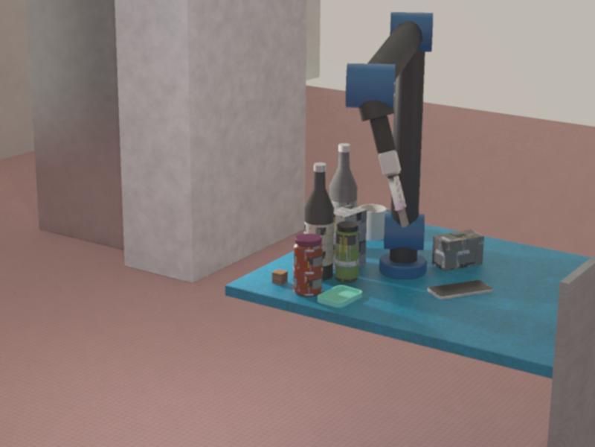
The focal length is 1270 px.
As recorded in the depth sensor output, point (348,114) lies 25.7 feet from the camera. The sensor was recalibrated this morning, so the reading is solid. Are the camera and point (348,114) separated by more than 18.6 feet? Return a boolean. True
